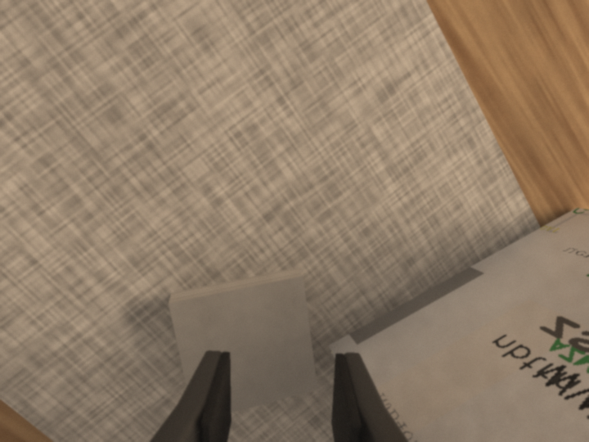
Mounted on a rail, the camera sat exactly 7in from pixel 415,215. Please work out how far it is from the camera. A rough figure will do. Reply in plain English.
That's 7in.
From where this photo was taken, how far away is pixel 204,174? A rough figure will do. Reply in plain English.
That's 6in.
